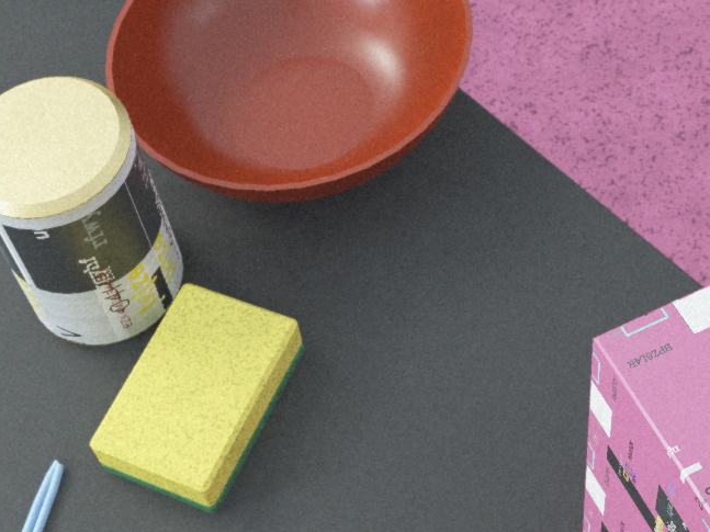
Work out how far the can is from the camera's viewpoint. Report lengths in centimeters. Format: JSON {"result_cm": 58.7}
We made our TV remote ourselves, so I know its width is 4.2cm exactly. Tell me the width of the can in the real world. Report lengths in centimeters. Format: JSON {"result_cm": 7.2}
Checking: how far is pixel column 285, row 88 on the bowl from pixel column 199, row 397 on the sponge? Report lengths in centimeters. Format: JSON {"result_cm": 19}
